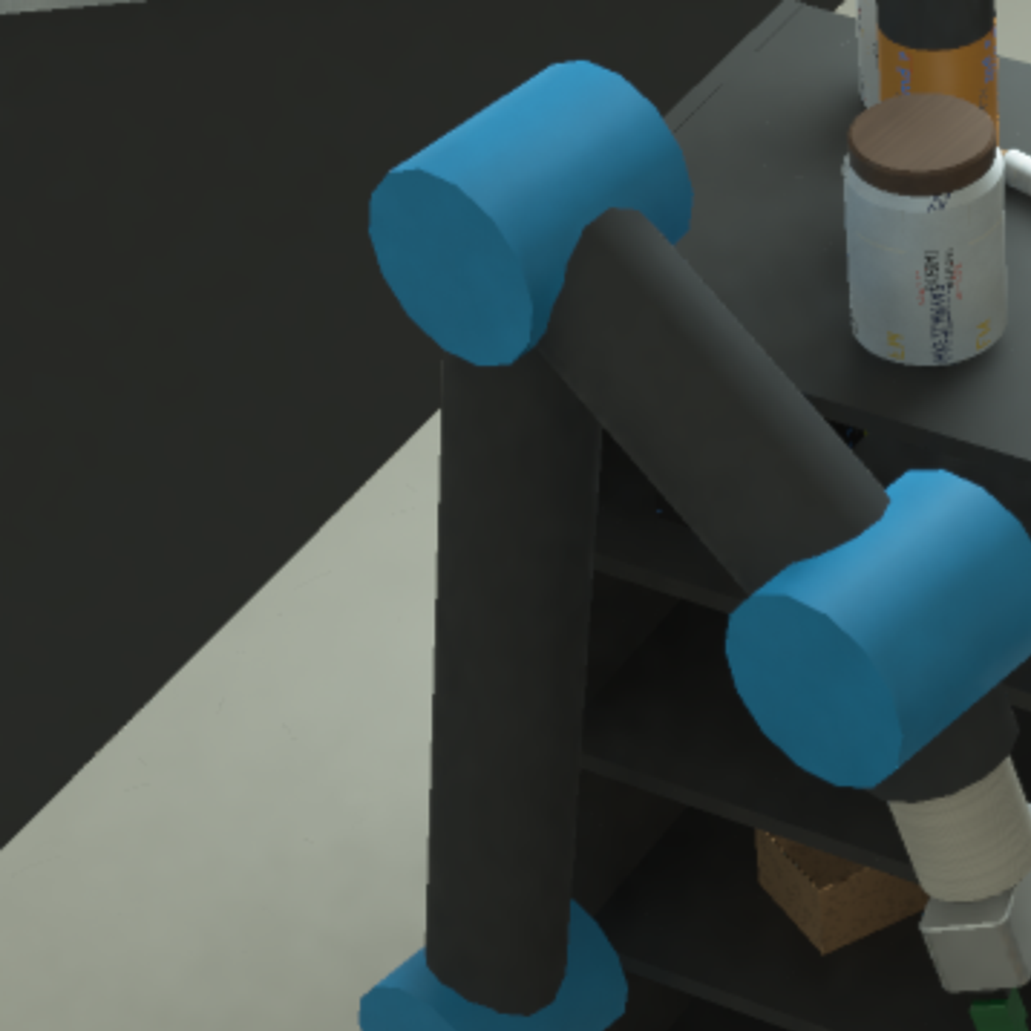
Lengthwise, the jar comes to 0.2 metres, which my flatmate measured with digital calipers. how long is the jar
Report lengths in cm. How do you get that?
Actual size ≈ 20.0 cm (your figure)
So the length is 20.0 cm.
